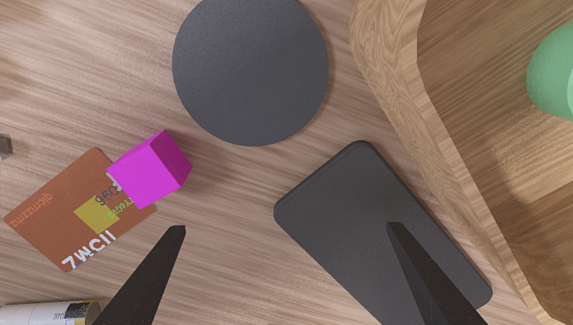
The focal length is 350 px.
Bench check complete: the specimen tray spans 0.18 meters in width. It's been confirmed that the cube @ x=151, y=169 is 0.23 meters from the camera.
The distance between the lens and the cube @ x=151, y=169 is 0.23 meters.
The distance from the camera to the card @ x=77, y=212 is 0.28 meters.
